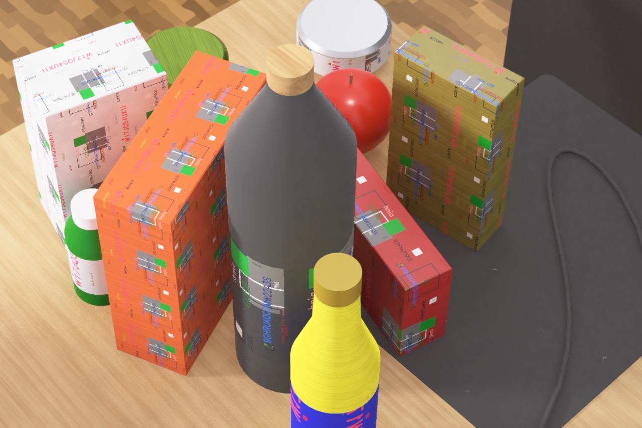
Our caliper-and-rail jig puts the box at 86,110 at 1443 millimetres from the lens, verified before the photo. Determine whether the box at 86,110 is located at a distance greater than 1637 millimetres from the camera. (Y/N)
N
